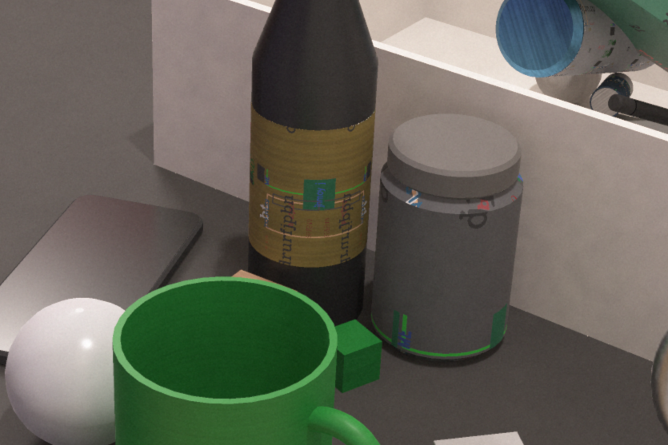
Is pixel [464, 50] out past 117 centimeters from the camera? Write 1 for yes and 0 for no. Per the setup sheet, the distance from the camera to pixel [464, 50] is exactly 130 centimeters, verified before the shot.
1.
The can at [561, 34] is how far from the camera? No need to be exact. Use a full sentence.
Along the camera's viewing axis, the can at [561, 34] is 100 centimeters out.
